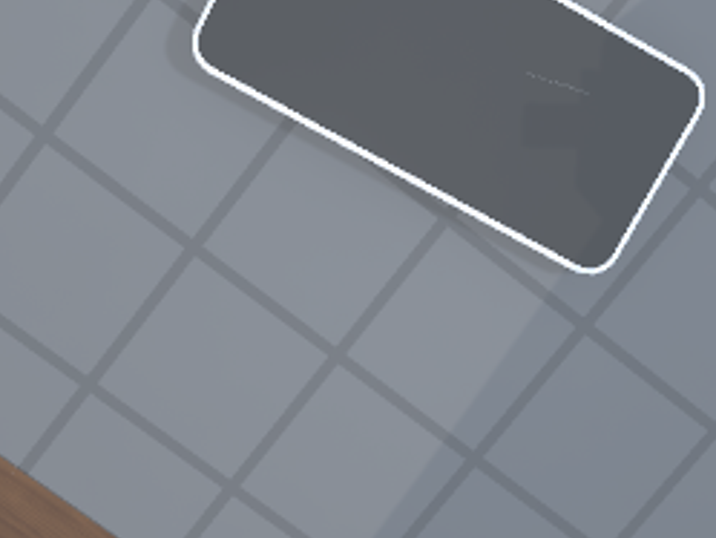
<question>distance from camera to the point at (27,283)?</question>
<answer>10.8 inches</answer>
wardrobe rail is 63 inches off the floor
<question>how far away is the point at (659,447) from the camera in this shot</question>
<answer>10.6 inches</answer>
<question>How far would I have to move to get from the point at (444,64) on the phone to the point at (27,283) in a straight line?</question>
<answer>5.9 inches</answer>
